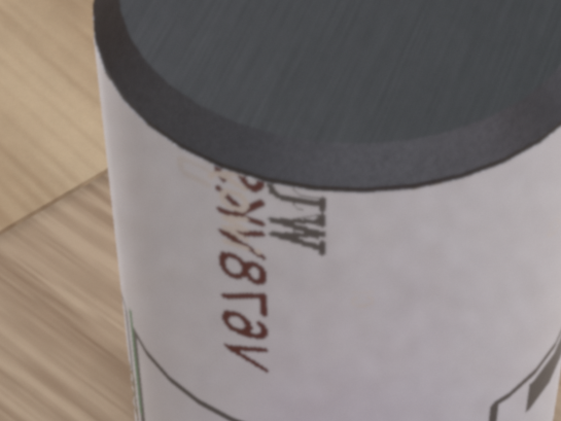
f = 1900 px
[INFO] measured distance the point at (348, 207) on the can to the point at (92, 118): 16.7 cm
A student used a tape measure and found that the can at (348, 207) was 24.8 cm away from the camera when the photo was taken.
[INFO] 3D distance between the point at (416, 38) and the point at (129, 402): 12.2 cm
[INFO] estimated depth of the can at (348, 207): 24.8 cm
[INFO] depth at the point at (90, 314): 37 cm
